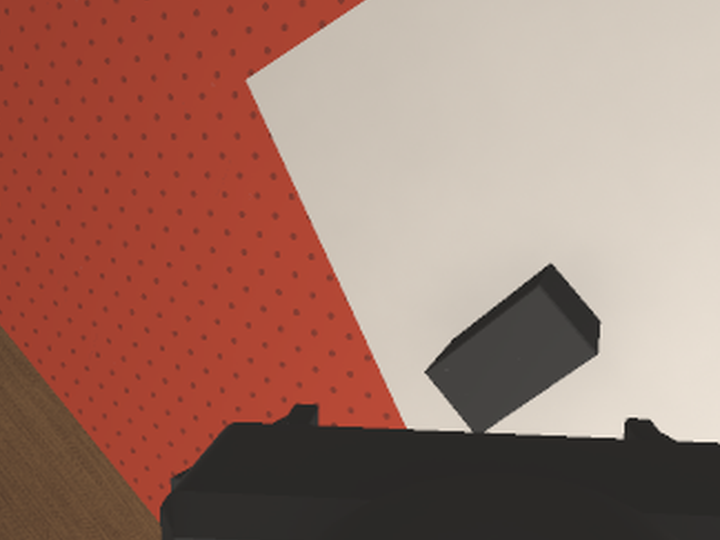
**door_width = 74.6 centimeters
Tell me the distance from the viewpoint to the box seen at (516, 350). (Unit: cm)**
22 centimeters

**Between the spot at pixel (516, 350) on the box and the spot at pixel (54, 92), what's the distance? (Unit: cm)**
32.1 centimeters

